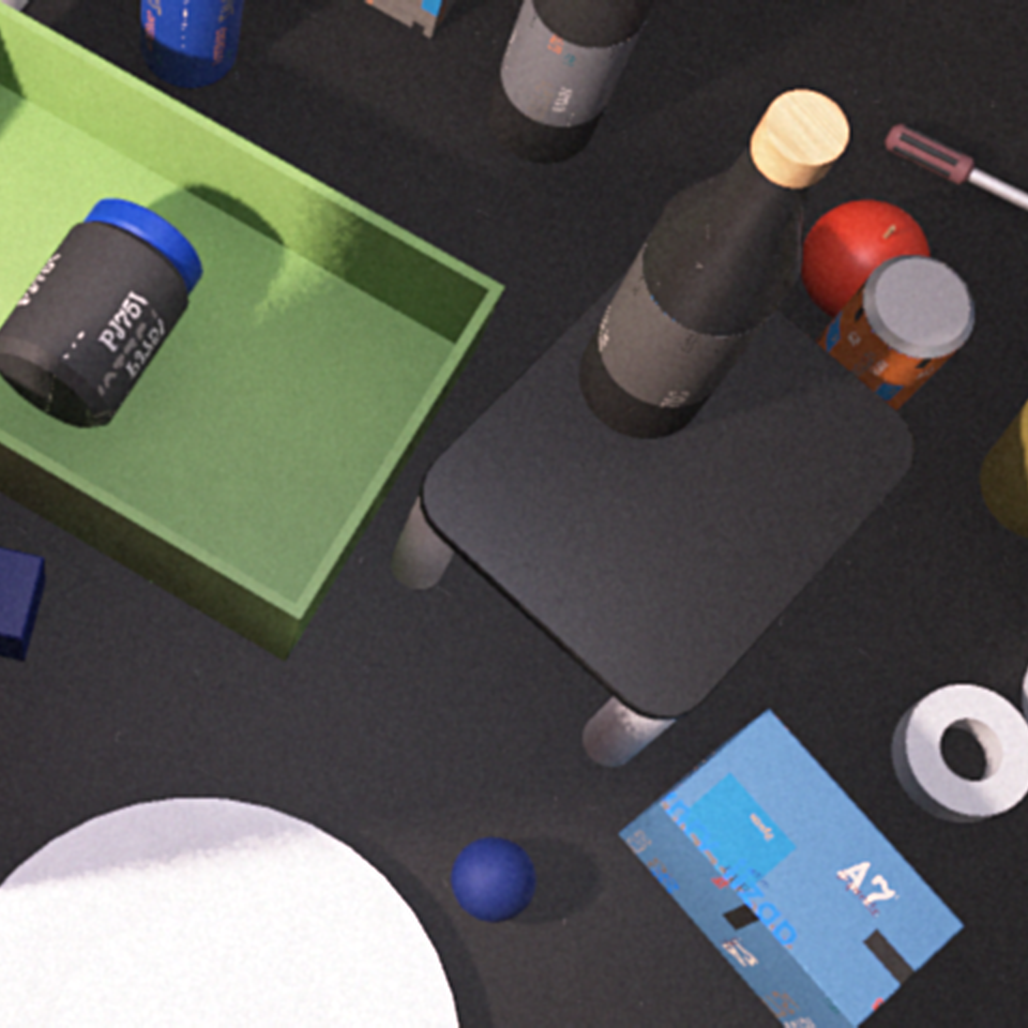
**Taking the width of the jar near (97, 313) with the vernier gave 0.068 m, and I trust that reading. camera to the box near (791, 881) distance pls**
0.9 m.

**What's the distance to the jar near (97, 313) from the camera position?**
0.968 m.

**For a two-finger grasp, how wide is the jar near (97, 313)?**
0.068 m.

